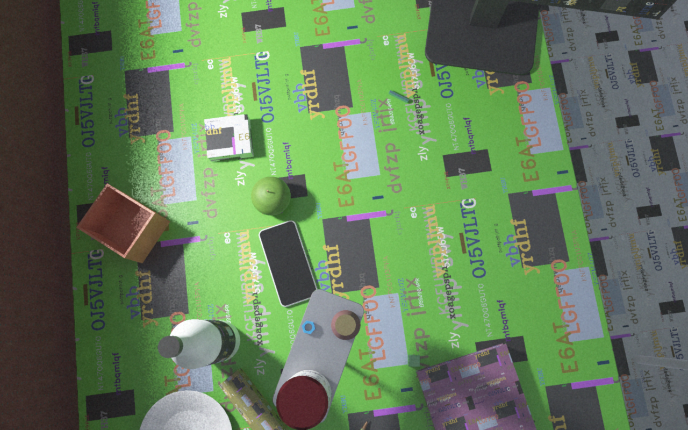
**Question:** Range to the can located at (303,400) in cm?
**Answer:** 81.3 cm.

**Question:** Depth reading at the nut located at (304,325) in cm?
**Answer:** 93 cm.

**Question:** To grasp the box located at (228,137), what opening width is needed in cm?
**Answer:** 8.8 cm.

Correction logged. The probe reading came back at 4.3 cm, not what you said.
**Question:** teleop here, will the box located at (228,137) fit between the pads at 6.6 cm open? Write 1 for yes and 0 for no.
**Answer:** 1

